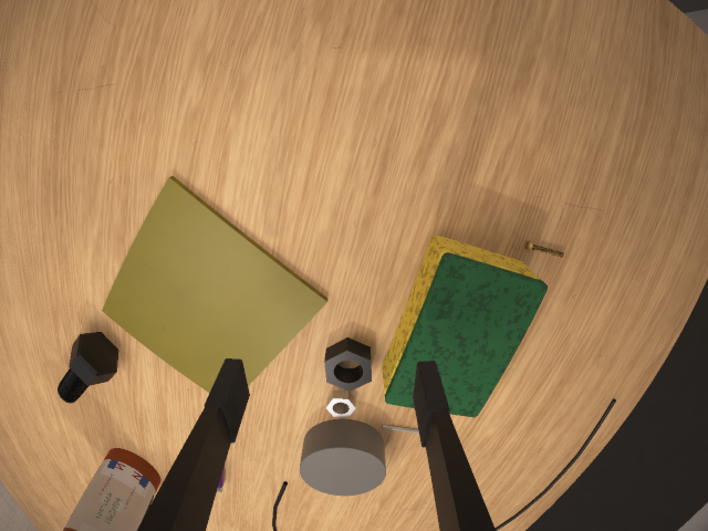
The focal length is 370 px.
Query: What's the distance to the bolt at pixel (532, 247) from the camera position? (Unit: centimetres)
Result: 18
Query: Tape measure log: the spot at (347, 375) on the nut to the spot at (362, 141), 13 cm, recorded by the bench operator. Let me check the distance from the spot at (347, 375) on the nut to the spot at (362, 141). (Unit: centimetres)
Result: 13
